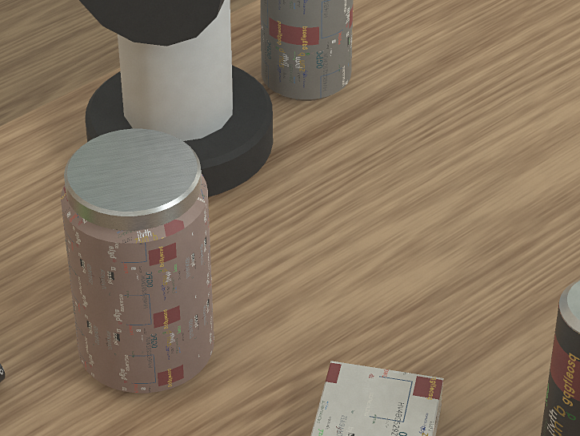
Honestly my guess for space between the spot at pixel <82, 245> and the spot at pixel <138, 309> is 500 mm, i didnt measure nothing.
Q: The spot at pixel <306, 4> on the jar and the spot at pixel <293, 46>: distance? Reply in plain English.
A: A string stretched from the spot at pixel <306, 4> on the jar to the spot at pixel <293, 46> would measure 40 mm.
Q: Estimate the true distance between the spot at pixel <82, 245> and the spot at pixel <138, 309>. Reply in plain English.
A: The segment joining the spot at pixel <82, 245> and the spot at pixel <138, 309> has a length of 54 mm.
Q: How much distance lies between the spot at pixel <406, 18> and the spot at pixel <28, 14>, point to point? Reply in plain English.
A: Measured point to point, the spot at pixel <406, 18> and the spot at pixel <28, 14> are 1427 mm apart.
